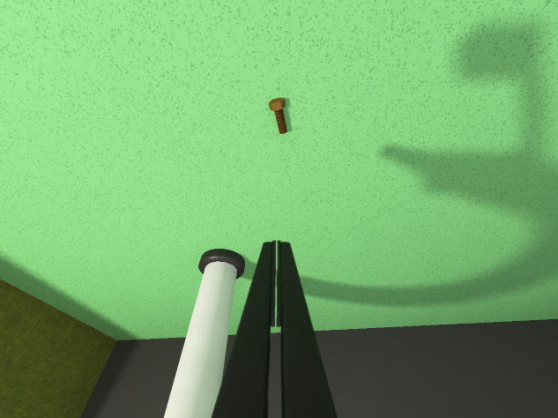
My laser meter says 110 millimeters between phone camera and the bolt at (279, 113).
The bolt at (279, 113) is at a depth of 110 millimeters.
